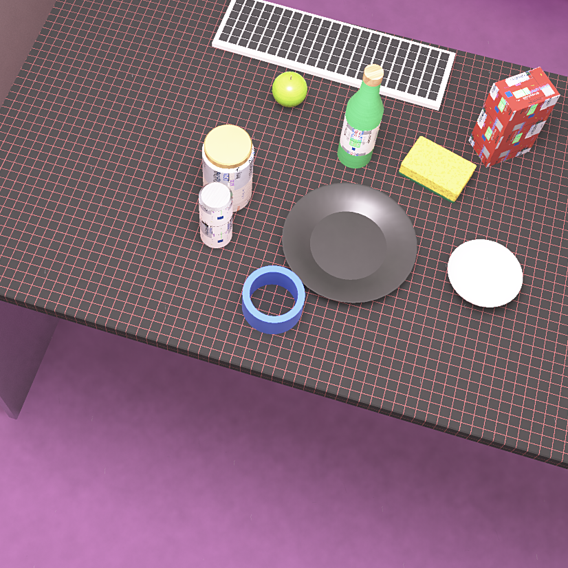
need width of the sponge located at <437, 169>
0.08 metres

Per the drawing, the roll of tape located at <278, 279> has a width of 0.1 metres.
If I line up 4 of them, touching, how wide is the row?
0.4 metres

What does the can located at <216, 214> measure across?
0.05 metres

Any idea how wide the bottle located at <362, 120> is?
0.06 metres

